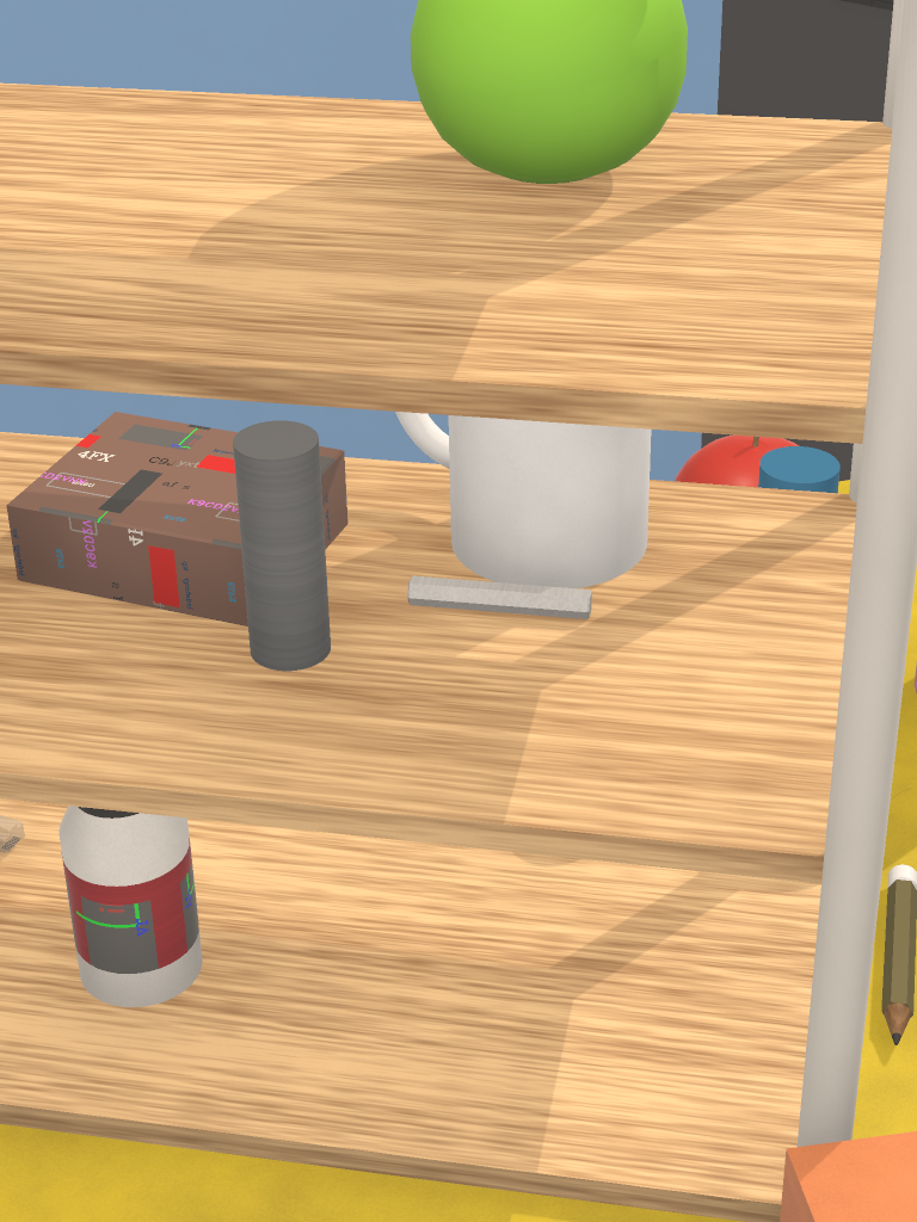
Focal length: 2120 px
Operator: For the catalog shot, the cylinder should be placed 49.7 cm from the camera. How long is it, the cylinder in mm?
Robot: 77 mm
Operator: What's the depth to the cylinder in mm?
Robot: 626 mm
